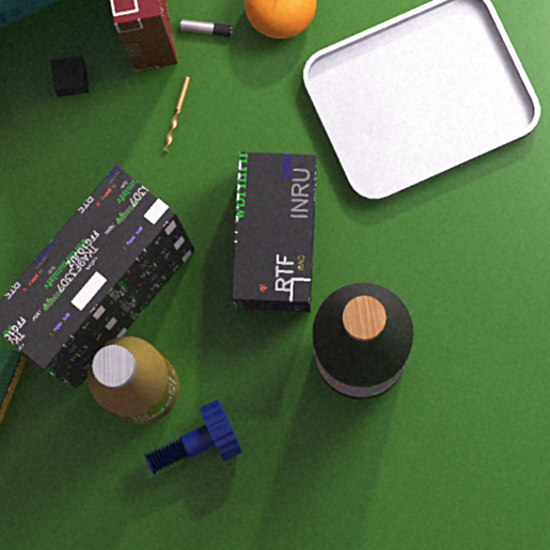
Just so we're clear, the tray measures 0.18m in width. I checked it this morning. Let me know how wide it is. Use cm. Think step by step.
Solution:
True size = 18.0 cm (given)
There's nothing to calculate: the width is 18.0 cm.
